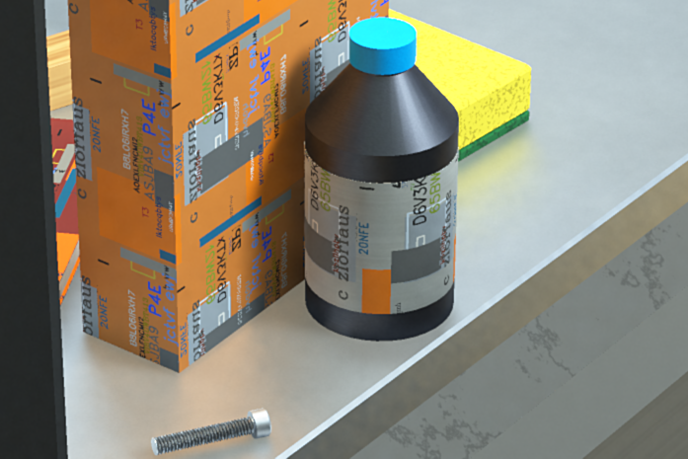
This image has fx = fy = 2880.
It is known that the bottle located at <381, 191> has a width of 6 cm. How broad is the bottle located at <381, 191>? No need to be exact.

6 cm

